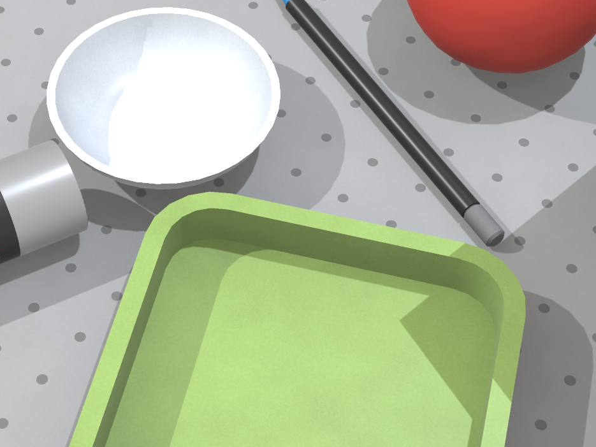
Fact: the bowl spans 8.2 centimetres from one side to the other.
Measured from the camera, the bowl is 53.6 centimetres away.
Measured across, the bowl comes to 8.2 centimetres.
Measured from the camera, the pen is 52.5 centimetres away.
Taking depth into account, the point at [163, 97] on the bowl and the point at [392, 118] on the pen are 8.4 centimetres apart.
